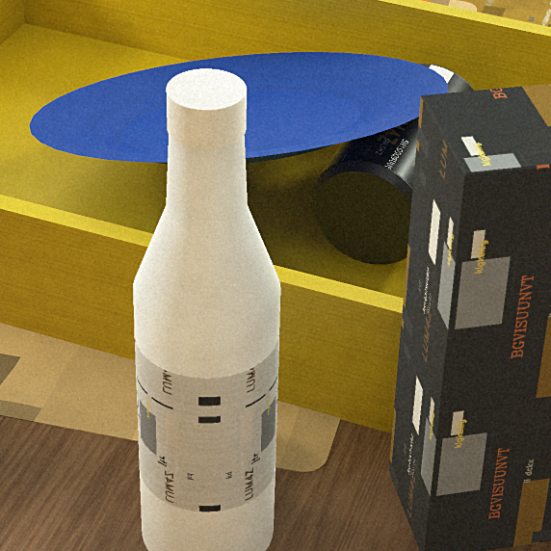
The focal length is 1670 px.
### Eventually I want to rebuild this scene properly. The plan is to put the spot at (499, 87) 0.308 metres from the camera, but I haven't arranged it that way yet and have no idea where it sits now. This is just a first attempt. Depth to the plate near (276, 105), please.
0.961 metres

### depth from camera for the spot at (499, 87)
1.022 metres

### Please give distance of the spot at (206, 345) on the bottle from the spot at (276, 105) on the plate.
0.326 metres

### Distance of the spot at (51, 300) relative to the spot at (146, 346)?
0.19 metres

